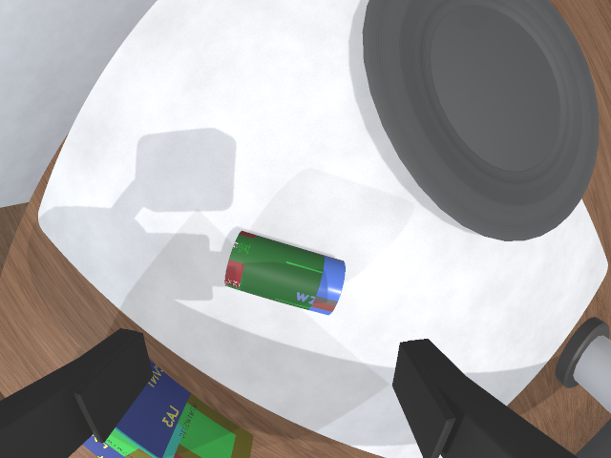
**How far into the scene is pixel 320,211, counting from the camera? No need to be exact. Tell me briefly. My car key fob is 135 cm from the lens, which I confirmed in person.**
Approximately 17 cm.

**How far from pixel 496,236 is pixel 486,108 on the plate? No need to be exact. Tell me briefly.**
About 9 cm, straight-line.

